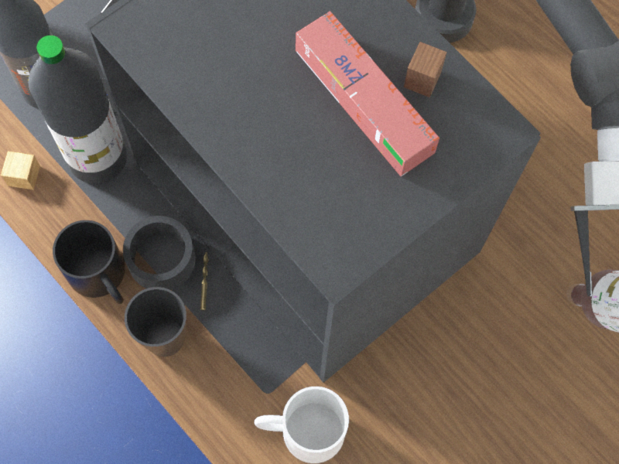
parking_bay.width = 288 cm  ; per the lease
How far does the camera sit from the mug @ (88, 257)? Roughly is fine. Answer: About 143 cm from the camera.
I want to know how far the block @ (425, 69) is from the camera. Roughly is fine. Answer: Estimated at 107 cm.
